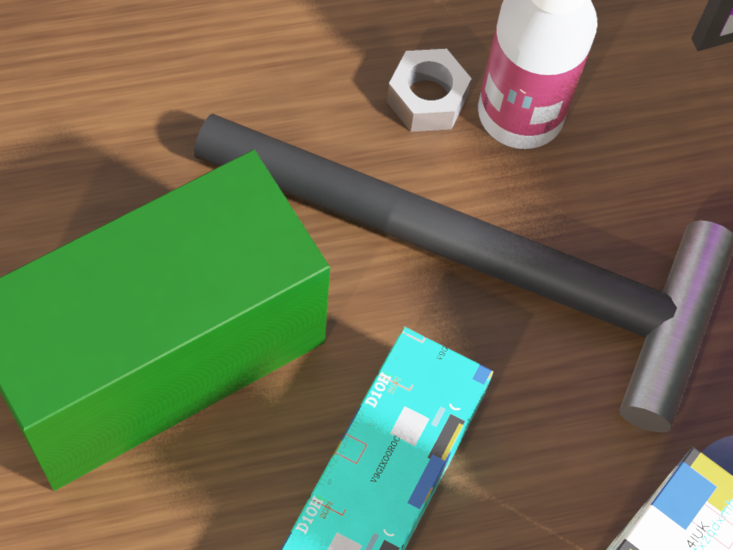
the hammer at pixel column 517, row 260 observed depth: 31in
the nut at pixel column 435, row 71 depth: 33in
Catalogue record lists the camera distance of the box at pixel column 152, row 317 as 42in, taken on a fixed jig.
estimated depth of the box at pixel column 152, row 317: 42in
